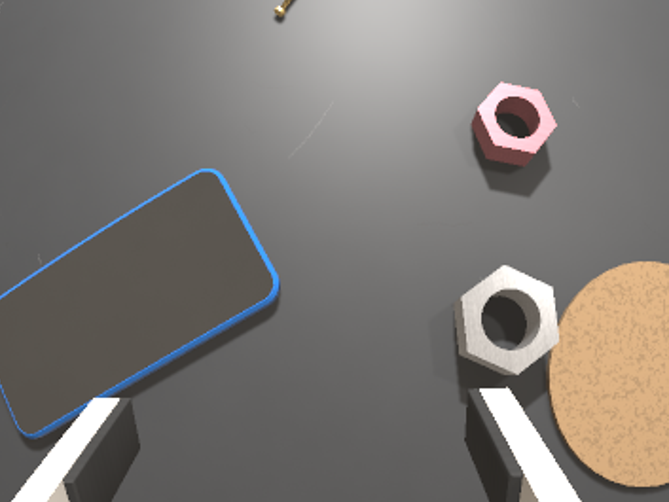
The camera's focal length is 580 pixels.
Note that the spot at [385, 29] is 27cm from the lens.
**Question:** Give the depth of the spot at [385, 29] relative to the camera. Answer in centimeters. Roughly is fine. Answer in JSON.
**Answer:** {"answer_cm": 27}

